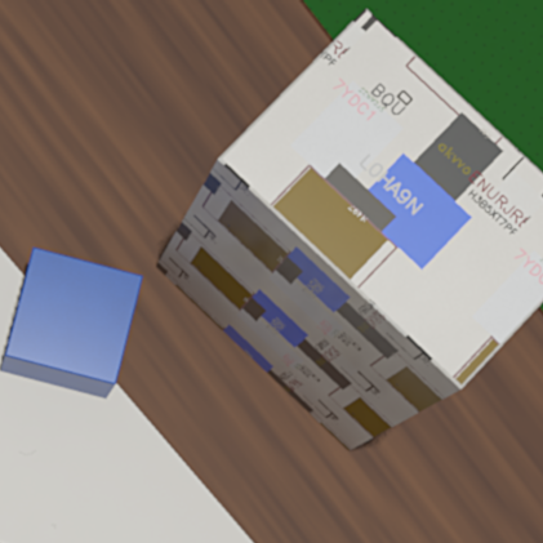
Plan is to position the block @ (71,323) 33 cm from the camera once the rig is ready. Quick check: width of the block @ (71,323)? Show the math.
Distance from the camera ≈ 77.6 cm
Edge pixels: (17, 309), (126, 337)
Size in the image = √((126 − 17)² + (337 − 309)²) = 113 px
Focal length ≈ 2280 px
Actual size = distance from the camera × size in the image ÷ focal length = 77.6 × 113 ÷ 2280 = 3.8 cm
